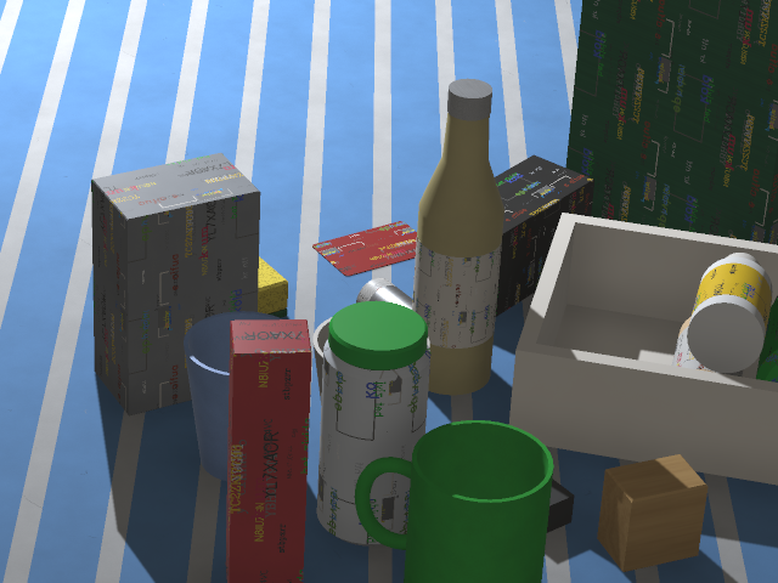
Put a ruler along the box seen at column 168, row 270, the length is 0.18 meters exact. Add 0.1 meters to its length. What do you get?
0.28 meters
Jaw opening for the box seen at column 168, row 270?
0.12 meters
